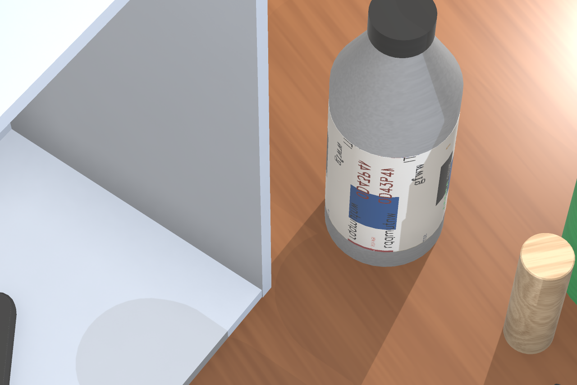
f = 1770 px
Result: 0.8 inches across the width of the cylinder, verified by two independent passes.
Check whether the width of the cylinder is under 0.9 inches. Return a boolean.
true
